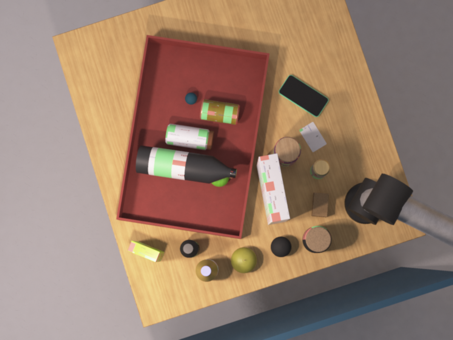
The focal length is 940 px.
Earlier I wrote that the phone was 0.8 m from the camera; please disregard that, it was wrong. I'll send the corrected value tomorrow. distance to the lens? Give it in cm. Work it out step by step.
Actual size ~ 7.6 cm
Edge pixels: (297, 105), (309, 86)
Size in pixels = sqrt((309 - 297)**2 + (105 - 86)**2) = 22 px
Distance = focal length * actual size / size in pixels = 940 * 7.6 / 22 = 324.7 cm
